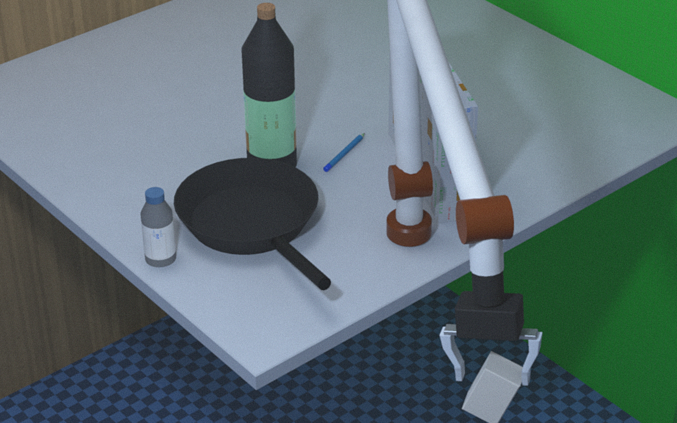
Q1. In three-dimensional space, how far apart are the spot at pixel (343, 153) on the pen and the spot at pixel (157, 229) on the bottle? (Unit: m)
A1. 0.43 m

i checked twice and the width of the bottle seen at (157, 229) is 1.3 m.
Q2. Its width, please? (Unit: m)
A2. It looks closer to 0.05 m, so I'd double-check that 1.3 m.

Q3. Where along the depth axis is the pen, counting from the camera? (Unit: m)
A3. 2.66 m

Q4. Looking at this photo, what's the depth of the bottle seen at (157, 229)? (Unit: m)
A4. 2.36 m

